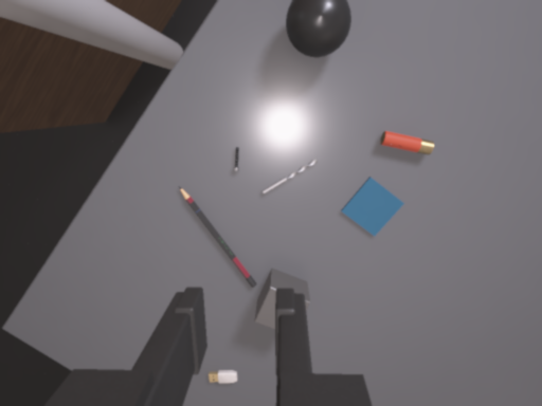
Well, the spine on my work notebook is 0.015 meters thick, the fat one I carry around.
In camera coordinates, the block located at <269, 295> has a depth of 0.36 meters.
